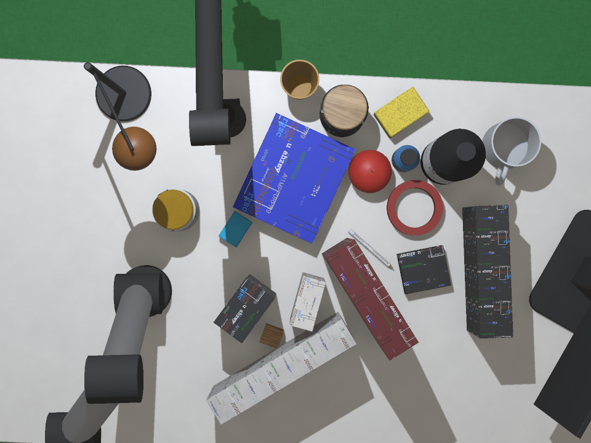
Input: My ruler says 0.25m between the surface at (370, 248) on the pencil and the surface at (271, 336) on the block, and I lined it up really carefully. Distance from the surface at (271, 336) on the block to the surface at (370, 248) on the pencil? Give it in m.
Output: 0.25m
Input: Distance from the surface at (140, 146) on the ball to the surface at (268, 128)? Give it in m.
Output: 0.44m
